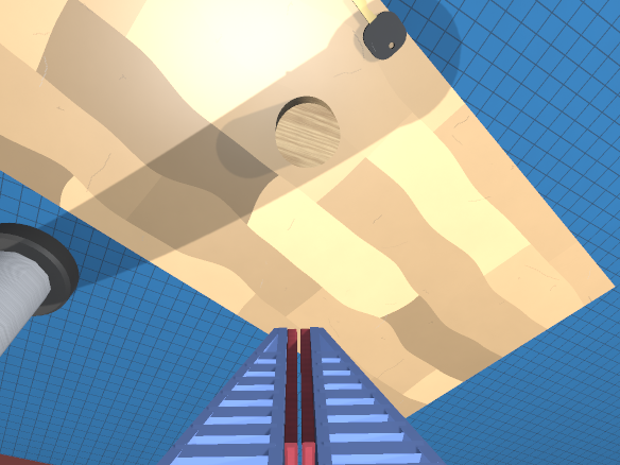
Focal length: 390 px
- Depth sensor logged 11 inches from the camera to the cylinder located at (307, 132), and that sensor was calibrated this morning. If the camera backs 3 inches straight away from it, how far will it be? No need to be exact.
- 14 inches.
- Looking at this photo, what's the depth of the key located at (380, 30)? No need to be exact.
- Approximately 11 inches.
